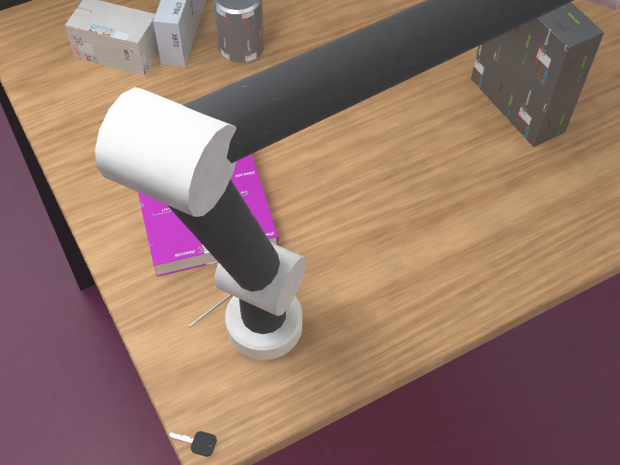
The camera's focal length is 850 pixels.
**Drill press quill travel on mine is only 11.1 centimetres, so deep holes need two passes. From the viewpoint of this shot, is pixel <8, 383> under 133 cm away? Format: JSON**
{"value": false}

